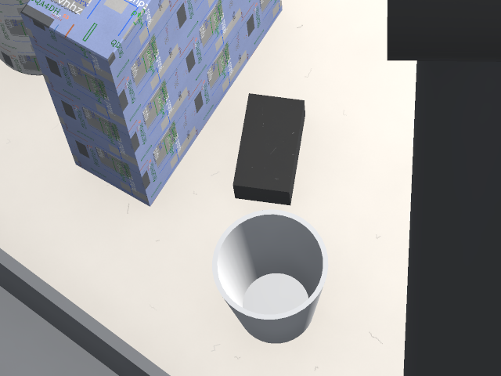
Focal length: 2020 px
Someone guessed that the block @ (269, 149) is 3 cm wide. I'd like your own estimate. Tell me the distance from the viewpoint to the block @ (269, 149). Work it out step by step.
Actual size ~ 3.7 cm
Edge pixels: (239, 144), (298, 154)
Size in pixels = sqrt((298 - 239)**2 + (154 - 144)**2) = 60 px
Distance from the camera = focal length * actual size / size in pixels = 2020 * 3.7 / 60 = 124.6 cm
